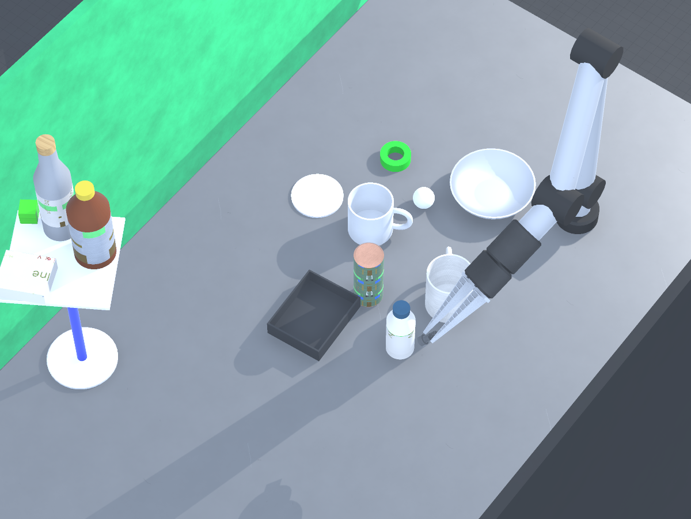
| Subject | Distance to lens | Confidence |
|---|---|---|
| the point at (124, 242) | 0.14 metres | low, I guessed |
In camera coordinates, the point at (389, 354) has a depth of 3.82 metres.
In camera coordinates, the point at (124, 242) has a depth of 4.15 metres.
